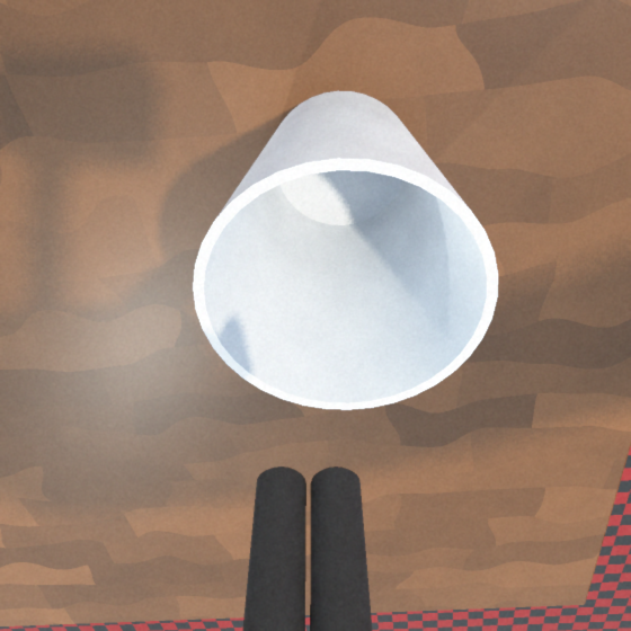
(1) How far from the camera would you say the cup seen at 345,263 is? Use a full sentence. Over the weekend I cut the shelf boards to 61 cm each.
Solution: The camera sees the cup seen at 345,263 at a depth of 25 cm.
